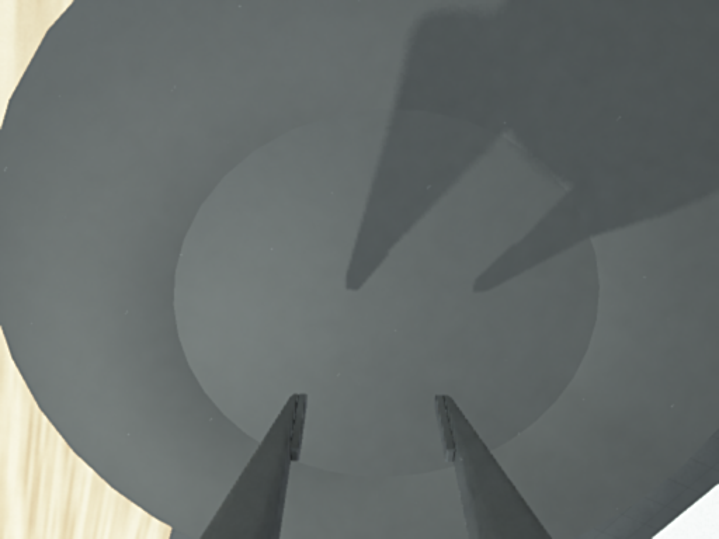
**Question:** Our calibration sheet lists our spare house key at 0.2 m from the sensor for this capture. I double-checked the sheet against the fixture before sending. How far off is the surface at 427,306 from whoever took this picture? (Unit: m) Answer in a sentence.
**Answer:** The surface at 427,306 sits 0.168 m from the camera.

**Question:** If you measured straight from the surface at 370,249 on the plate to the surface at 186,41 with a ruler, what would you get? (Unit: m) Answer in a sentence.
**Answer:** Going straight from the surface at 370,249 on the plate to the surface at 186,41 covers 0.08 m.

